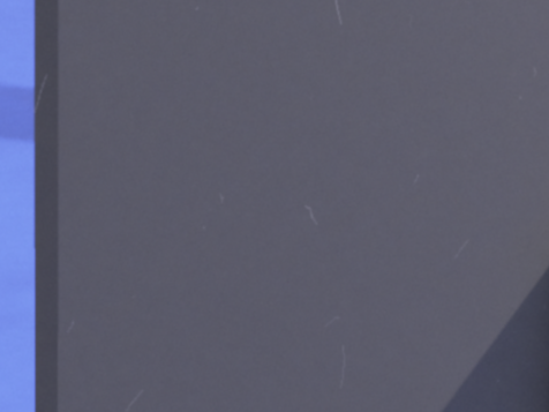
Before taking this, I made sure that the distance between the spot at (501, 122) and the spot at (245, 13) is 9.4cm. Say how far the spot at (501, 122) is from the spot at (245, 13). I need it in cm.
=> 9.4cm
